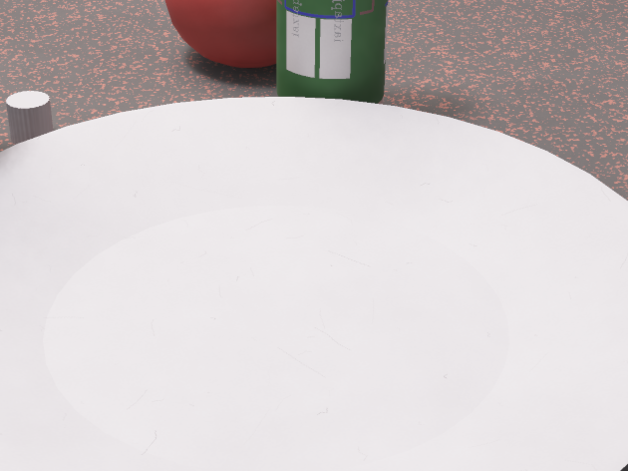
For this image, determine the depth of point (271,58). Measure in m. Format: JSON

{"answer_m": 0.534}

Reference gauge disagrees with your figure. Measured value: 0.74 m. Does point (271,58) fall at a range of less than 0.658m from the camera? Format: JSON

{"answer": false}

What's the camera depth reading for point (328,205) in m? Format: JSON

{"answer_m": 0.603}

